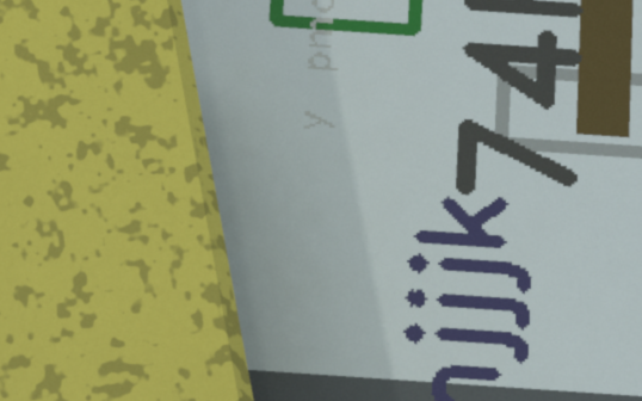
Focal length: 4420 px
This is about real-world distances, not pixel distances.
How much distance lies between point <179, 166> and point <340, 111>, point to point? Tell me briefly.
Straight line: 5.5 centimeters.
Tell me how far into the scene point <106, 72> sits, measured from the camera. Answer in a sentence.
The depth is 56.6 centimeters.
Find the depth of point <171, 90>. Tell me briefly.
56.6 centimeters from the camera.
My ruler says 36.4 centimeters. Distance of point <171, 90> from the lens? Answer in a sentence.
That's given as 36.4 centimeters.
